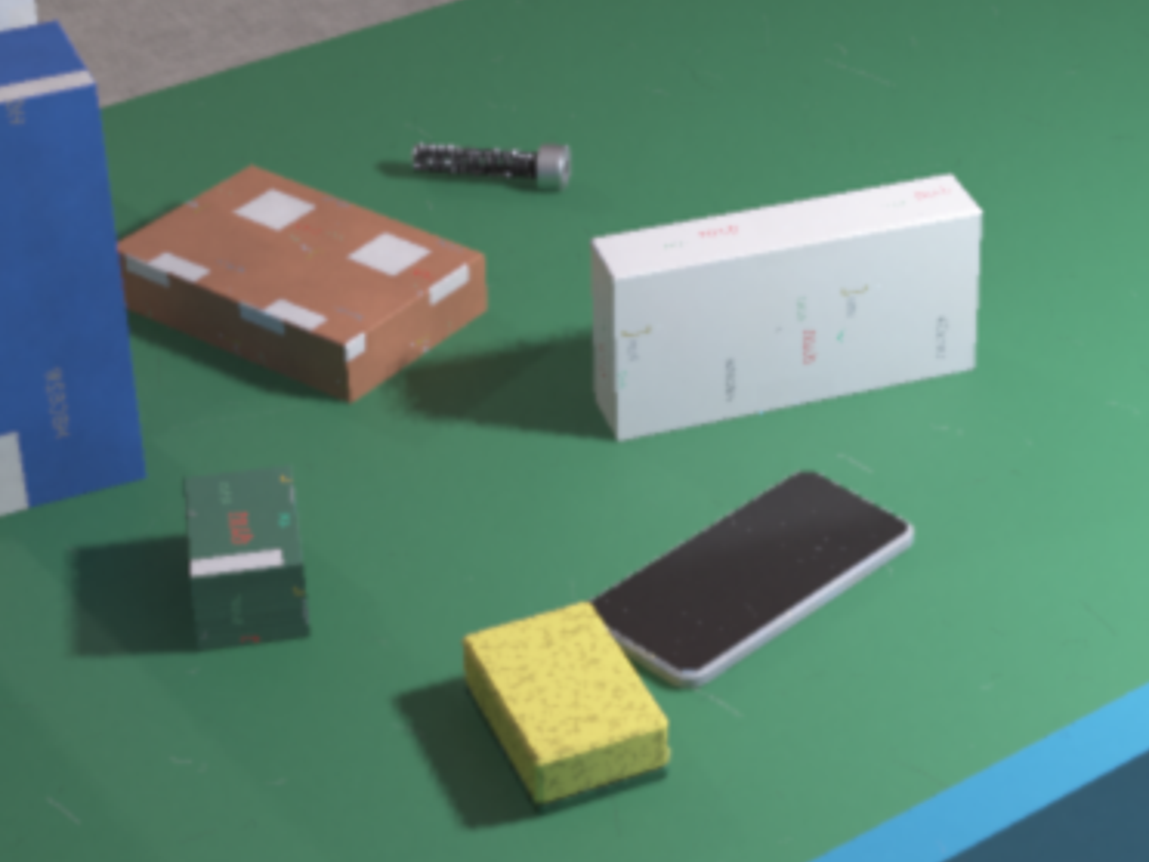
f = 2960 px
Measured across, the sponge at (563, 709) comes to 2.4 inches.
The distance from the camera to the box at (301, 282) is 57.5 inches.
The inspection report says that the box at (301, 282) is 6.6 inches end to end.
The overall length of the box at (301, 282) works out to 6.6 inches.
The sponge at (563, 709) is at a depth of 47.4 inches.
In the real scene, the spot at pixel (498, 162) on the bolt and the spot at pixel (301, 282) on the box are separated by 6.9 inches, point to point.
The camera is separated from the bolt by 63.5 inches.
